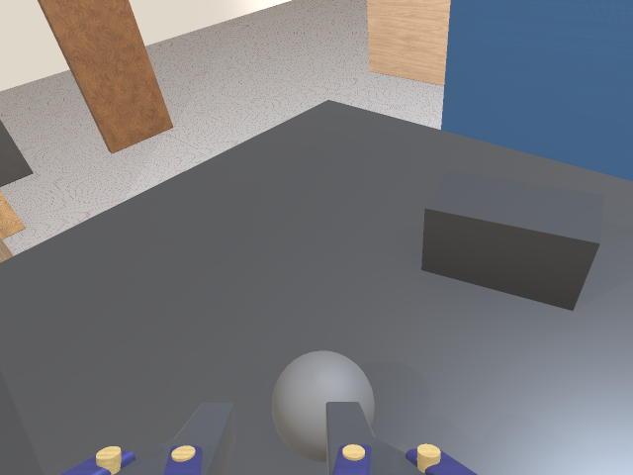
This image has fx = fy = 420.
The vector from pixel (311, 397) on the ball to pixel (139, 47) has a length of 99.9 in.
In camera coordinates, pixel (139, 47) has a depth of 88.6 in.
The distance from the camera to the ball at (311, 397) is 5.8 in.
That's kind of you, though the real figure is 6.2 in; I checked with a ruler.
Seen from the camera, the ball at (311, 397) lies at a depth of 6.2 in.
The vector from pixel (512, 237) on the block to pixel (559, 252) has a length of 0.9 in.
